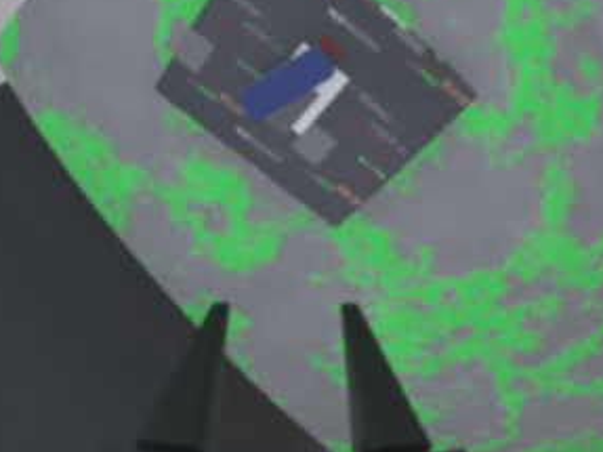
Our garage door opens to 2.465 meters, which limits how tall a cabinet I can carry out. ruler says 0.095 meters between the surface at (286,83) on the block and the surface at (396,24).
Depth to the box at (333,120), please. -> Roughly 0.34 meters
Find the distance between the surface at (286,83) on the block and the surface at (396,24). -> 0.095 meters
